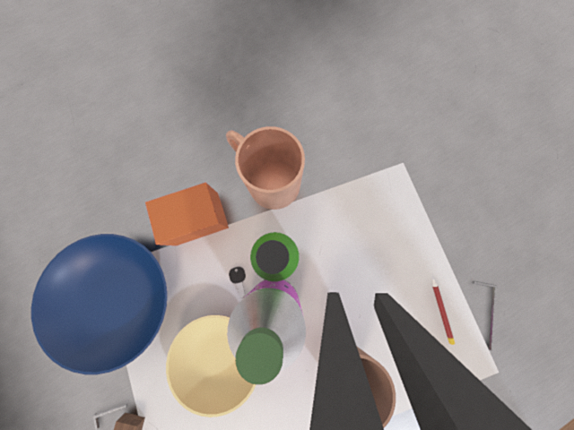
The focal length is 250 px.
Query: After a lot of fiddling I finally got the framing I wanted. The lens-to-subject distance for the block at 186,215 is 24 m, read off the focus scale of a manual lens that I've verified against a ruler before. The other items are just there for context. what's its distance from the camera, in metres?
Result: It looks closer to 0.301 m, so I'd double-check that 24 m.
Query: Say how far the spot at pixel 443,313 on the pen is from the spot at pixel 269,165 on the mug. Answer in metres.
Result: around 0.31 m
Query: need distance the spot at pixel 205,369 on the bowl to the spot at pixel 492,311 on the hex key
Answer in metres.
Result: around 0.386 m
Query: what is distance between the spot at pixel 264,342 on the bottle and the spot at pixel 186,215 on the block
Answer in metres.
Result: around 0.196 m
